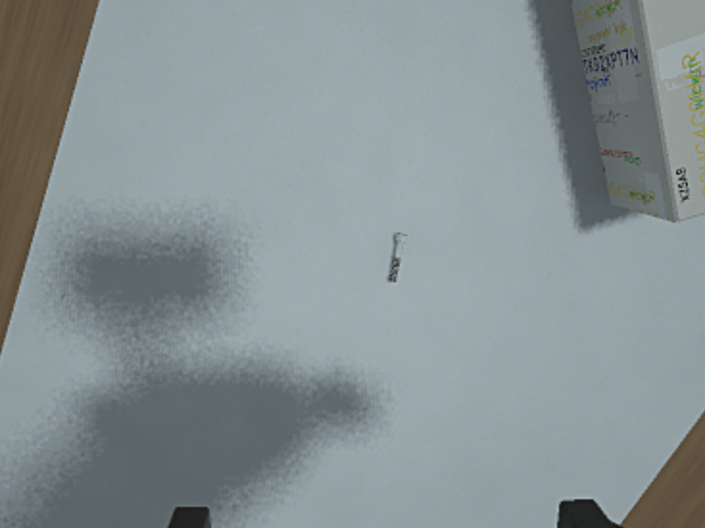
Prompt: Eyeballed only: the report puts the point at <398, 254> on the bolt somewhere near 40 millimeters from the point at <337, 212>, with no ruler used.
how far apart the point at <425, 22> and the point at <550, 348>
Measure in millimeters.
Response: 142 millimeters

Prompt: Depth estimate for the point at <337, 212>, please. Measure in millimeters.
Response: 218 millimeters

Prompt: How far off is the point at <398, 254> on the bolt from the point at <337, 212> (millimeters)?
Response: 30 millimeters

